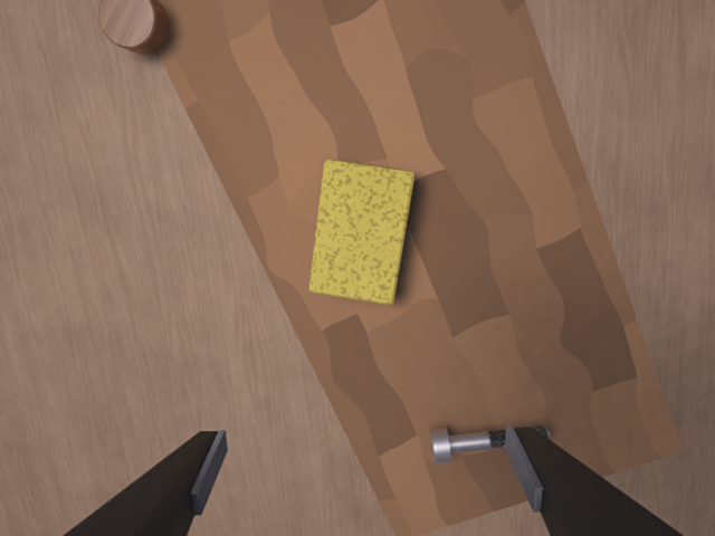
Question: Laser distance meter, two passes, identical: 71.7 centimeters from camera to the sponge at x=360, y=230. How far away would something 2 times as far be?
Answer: 143.4 centimeters.

